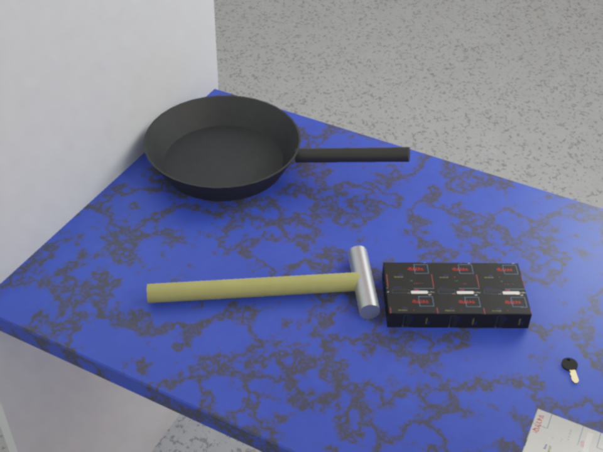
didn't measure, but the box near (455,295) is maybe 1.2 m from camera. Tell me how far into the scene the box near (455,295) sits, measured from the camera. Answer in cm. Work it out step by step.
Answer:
True span ≈ 18.3 cm
Edges: (383, 294), (526, 295)
Span in pixels = √((526 - 383)² + (295 - 294)²) = 143 px
Focal length ≈ 870 px
Distance from the camera = focal length · true span / span in pixels = 870 · 18.3 / 143 = 111.3 cm
